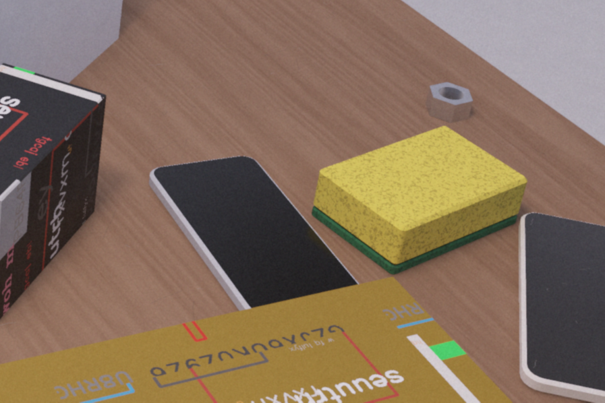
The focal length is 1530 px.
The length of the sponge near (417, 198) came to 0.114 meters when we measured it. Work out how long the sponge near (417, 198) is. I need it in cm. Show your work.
Real size = 11.4 cm (given)
There's nothing to calculate: the length is 11.4 cm.
